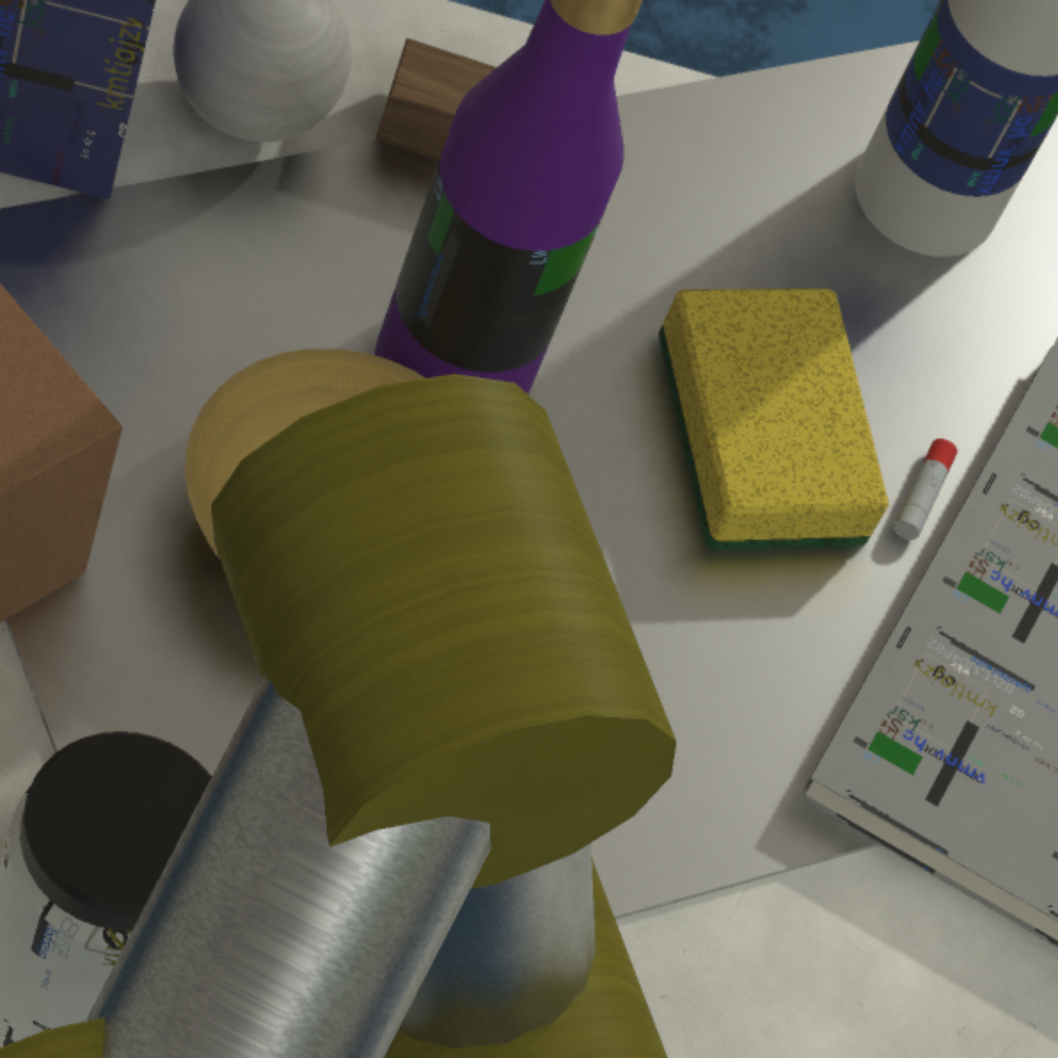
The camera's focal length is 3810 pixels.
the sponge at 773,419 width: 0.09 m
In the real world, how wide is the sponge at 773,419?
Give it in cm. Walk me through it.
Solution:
Real size: about 9.0 cm (your figure)
No estimate is needed, so the answer is 9.0 cm.
